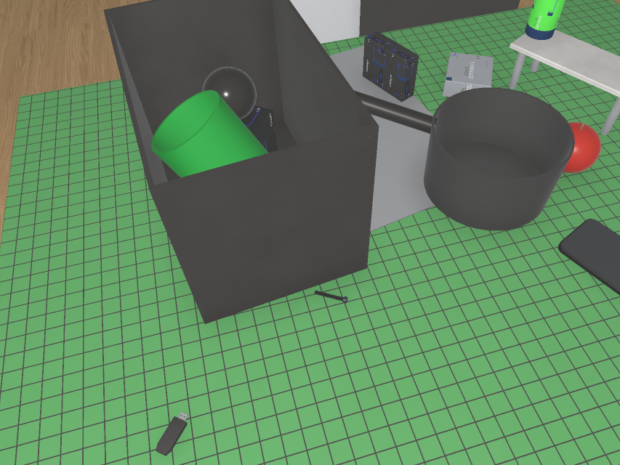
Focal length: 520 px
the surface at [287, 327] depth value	58 centimetres
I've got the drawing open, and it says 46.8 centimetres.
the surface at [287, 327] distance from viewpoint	46.8 centimetres
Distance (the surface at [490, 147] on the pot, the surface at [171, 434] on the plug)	45 centimetres
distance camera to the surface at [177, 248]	38.3 centimetres
